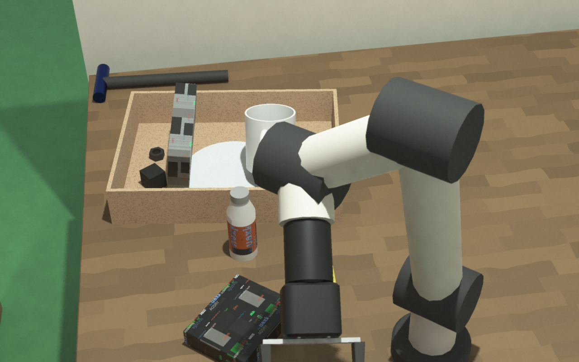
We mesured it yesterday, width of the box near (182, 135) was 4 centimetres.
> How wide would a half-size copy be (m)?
0.02
